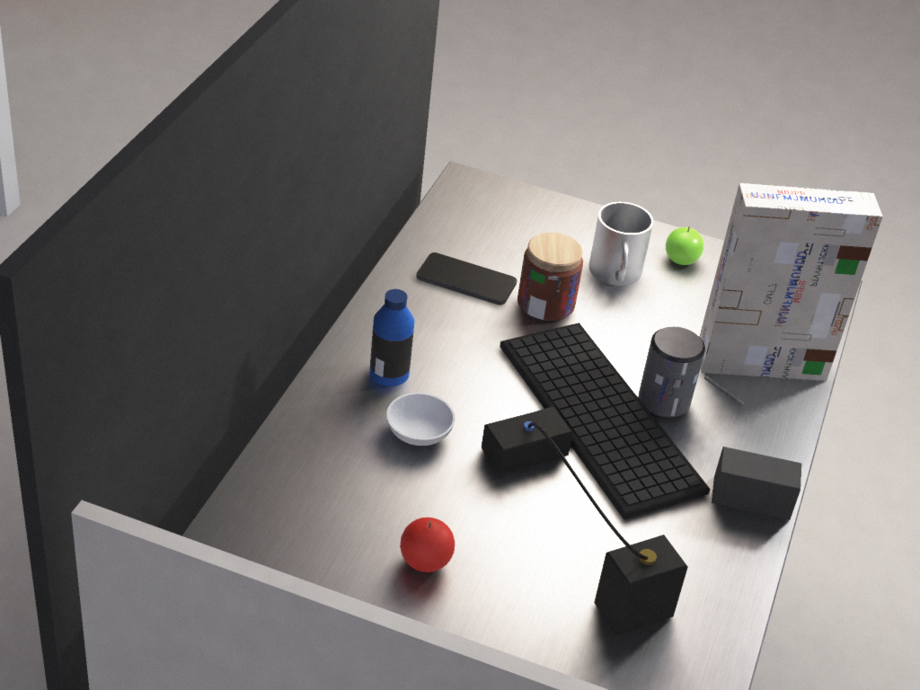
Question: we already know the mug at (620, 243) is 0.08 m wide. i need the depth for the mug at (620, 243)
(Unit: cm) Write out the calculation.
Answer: True size ≈ 8.0 cm (from the question)
Opposite edges: (594, 238), (647, 249)
Size in the image = √((647 - 594)² + (249 - 238)²) = 54 px
Focal length ≈ 1500 px
Distance from the camera = focal length × true size / size in the image = 1500 × 8.0 / 54 = 222.2 cm
